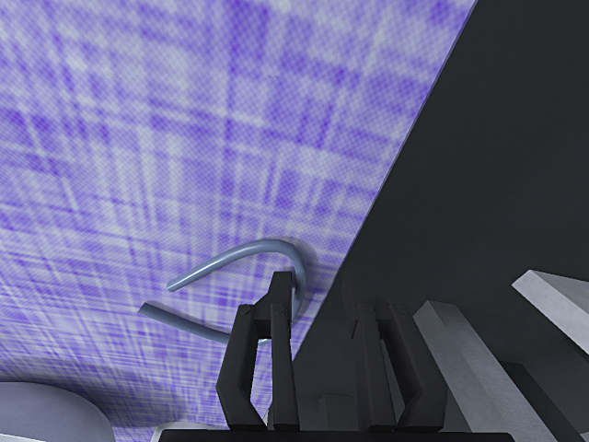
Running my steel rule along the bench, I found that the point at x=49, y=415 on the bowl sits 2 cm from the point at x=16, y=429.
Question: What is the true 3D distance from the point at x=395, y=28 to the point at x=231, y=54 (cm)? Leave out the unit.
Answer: 6

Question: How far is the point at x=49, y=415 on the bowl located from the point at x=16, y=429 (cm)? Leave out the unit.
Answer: 2

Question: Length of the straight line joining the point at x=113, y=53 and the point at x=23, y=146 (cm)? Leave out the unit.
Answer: 6

